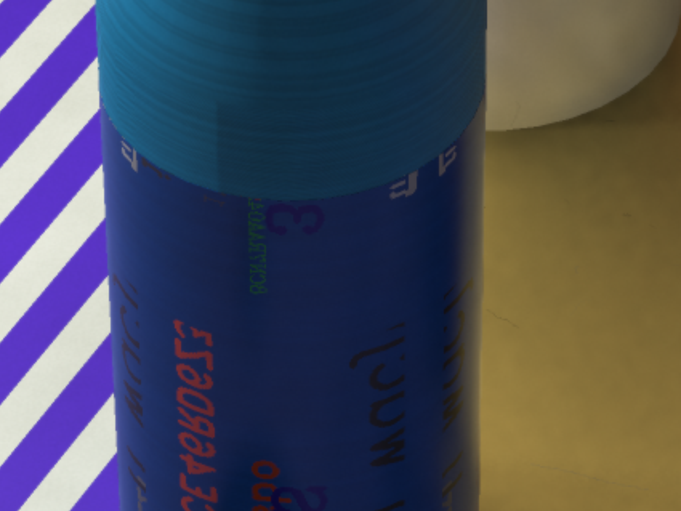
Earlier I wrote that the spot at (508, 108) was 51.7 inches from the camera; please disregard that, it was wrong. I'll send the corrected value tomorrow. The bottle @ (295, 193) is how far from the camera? 35.8 inches
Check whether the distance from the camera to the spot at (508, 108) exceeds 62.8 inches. No
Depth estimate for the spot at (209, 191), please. 35.9 inches
